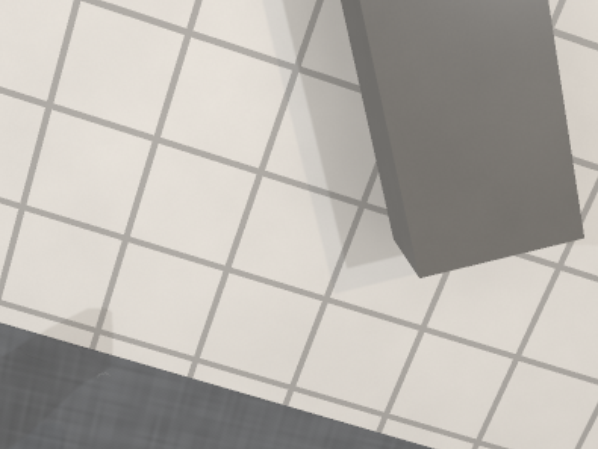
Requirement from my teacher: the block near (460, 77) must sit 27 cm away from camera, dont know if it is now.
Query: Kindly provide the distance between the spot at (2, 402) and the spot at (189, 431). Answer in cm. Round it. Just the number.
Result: 8
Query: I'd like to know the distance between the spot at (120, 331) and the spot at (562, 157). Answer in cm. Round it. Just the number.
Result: 17
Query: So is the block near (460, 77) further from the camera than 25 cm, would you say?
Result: nope
